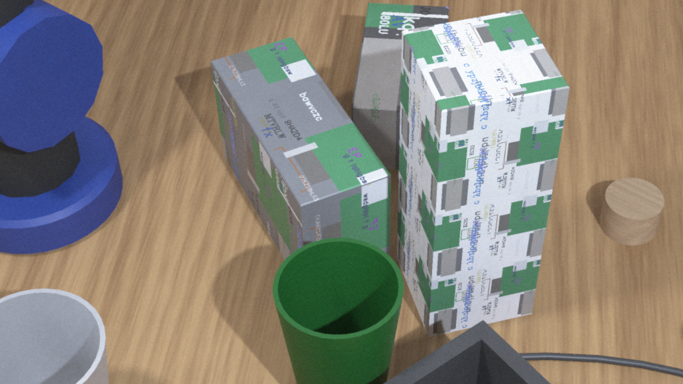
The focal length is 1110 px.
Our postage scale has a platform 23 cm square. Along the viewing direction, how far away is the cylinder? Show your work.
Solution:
Real span ≈ 4.1 cm
Opposite edges: (603, 204), (660, 218)
Apparent span = sqrt((660 - 603)^2 + (218 - 204)^2) = 59 px
Distance = focal length * real span / apparent span = 1110 * 4.1 / 59 = 77.1 cm
